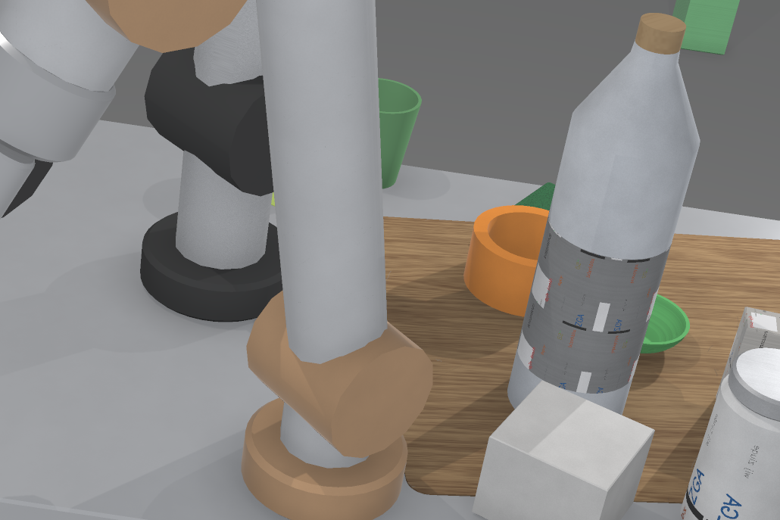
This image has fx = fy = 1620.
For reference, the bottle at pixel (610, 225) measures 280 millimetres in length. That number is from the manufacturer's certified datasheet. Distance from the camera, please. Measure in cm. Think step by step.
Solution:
Real size = 28.0 cm (as stated)
Opposite edges: (573, 393), (663, 14)
Apparent size = √((663 − 573)² + (393 − 14)²) = 390 px
Distance = focal length × real size / apparent size = 1620 × 28.0 / 390 = 116.3 cm
